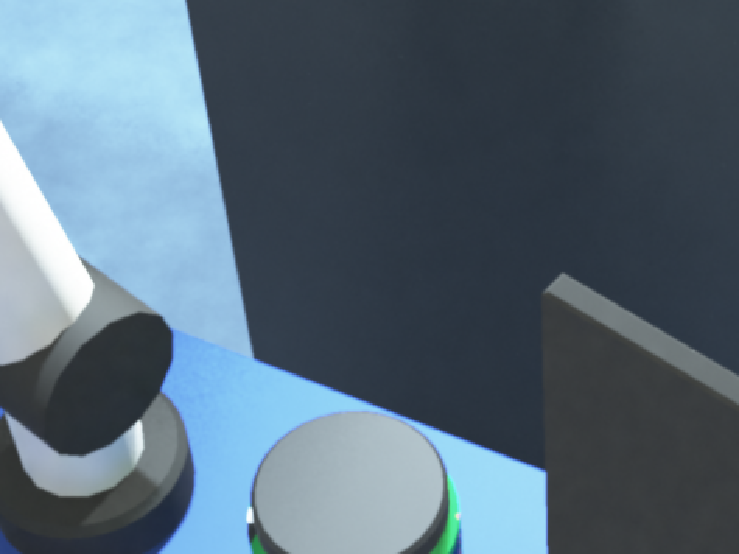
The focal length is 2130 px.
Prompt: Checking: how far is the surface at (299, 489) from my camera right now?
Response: 83.9 centimeters

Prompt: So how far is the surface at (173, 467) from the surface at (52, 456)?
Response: 5.9 centimeters

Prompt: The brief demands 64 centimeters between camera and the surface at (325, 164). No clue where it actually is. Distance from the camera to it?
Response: 148.3 centimeters

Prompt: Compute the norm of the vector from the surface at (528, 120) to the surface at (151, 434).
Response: 43.3 centimeters

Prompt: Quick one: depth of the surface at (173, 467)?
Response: 98.6 centimeters

